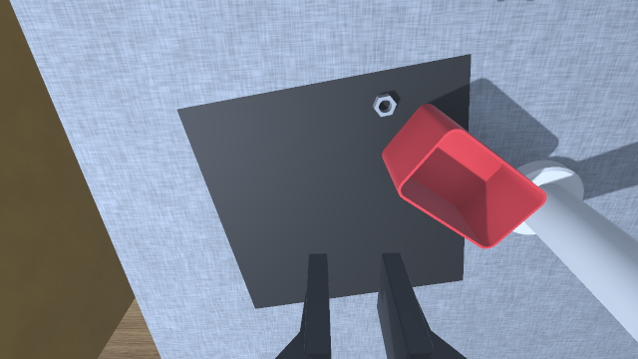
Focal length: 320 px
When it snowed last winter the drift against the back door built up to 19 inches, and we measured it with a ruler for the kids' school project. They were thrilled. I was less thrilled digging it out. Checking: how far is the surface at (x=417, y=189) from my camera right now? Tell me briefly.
The surface at (x=417, y=189) sits 13 inches from the camera.

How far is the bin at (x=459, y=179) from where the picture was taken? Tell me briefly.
The depth of the bin at (x=459, y=179) is 14 inches.

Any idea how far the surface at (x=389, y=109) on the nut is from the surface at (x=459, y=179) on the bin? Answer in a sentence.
Between the surface at (x=389, y=109) on the nut and the surface at (x=459, y=179) on the bin, the distance is 5 inches.

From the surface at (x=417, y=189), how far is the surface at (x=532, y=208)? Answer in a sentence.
Measured point to point, the surface at (x=417, y=189) and the surface at (x=532, y=208) are 4 inches apart.

